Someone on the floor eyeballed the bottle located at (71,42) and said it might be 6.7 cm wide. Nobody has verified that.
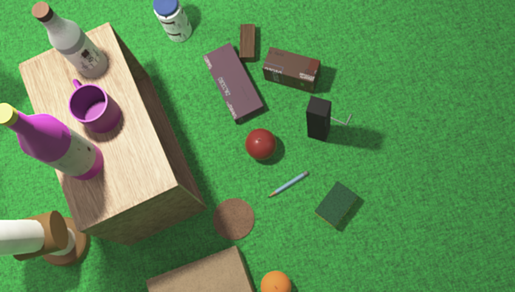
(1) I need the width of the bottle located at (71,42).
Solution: My estimate is 5.8 cm.
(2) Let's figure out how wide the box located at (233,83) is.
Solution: About 7.7 cm across.
